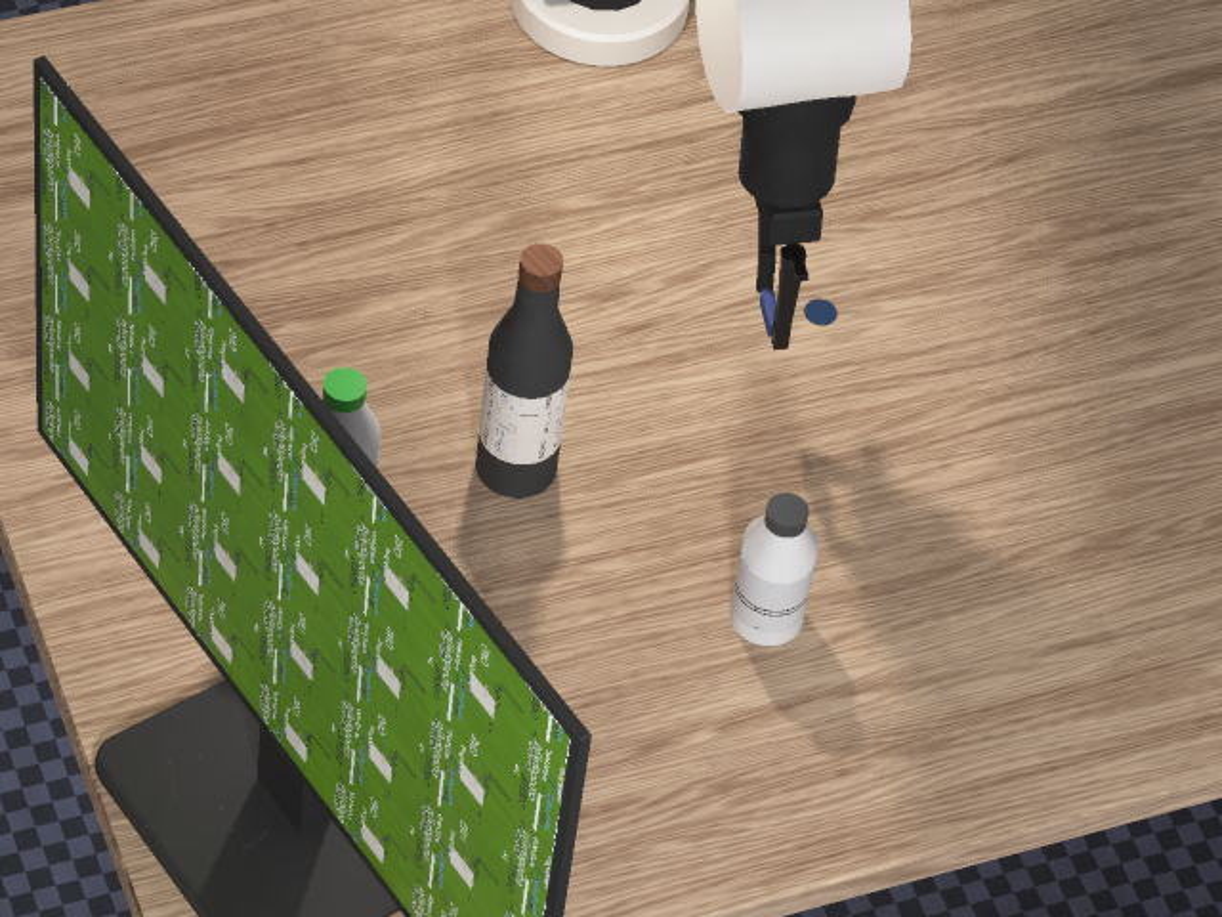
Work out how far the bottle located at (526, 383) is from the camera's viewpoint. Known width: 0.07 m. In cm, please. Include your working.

Physical size ≈ 7.0 cm, as given
Opposite edges: (488, 365), (569, 376)
Size in pixels = √((569 - 488)² + (376 - 365)²) = 82 px
Focal length ≈ 4530 px
Distance = focal length · physical size / size in pixels = 4530 · 7.0 / 82 = 386.7 cm
